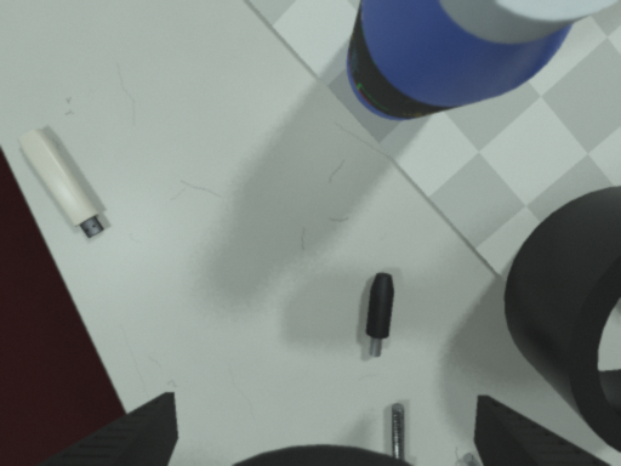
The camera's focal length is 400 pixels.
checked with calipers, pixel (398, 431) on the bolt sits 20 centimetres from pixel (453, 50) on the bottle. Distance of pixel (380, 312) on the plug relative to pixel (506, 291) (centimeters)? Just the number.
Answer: 6.6
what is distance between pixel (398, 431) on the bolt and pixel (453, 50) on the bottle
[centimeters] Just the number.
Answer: 20
